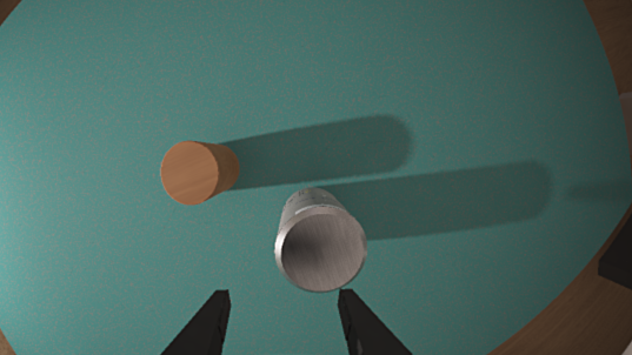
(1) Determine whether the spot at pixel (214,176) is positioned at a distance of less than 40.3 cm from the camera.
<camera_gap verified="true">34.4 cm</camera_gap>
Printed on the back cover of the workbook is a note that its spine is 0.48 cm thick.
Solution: Yes.
